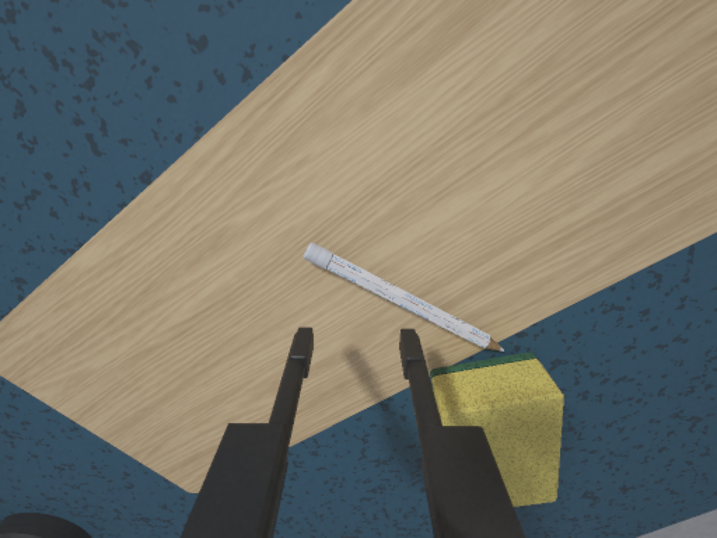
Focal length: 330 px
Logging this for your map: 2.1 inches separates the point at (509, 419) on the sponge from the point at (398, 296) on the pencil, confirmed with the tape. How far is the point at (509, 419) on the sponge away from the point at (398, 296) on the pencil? The direct distance between the point at (509, 419) on the sponge and the point at (398, 296) on the pencil works out to 2.1 inches.
